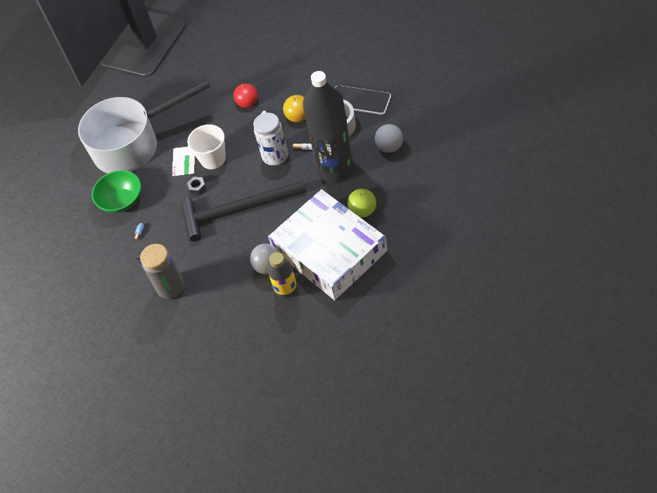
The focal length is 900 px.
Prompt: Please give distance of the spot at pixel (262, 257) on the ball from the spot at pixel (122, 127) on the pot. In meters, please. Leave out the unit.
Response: 0.6

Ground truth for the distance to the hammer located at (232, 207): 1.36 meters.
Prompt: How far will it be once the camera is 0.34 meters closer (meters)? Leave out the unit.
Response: 1.02

